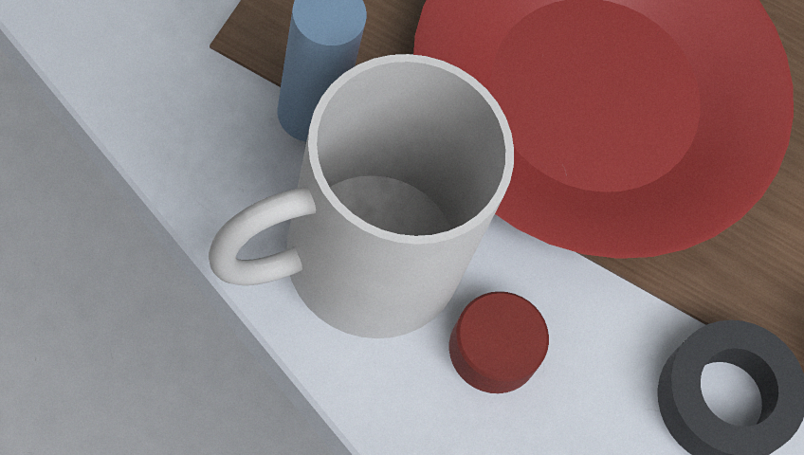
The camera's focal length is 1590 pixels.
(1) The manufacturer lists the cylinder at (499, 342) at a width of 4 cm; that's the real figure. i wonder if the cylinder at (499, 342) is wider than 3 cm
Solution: yes
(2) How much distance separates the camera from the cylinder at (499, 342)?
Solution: 69 cm
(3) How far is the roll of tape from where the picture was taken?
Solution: 71 cm
